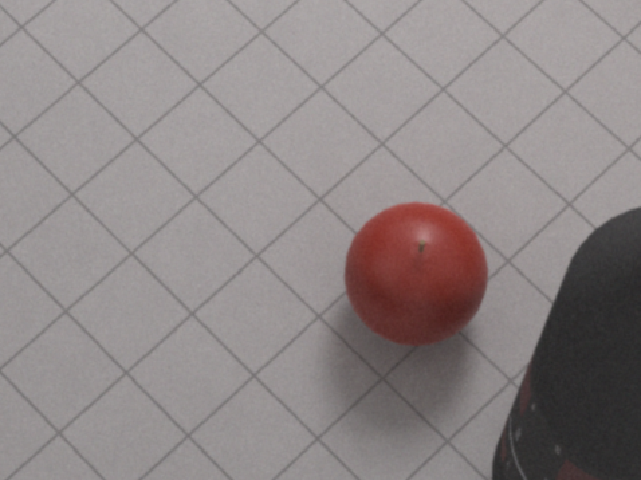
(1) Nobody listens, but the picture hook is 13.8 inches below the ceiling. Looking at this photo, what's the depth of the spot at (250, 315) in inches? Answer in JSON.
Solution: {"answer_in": 40.5}
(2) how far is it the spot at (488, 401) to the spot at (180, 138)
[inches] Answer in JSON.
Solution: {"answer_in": 8}
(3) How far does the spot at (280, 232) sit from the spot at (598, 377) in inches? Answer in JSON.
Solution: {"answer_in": 11.9}
